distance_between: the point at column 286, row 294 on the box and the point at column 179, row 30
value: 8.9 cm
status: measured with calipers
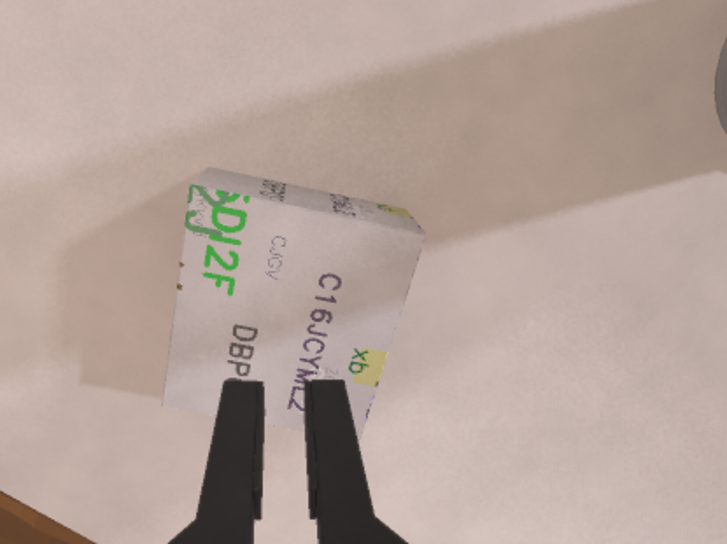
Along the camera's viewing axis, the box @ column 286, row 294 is 15.6 cm out.
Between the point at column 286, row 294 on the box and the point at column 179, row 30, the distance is 8.9 cm.
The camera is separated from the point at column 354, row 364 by 16.7 cm.
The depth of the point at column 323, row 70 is 16.8 cm.
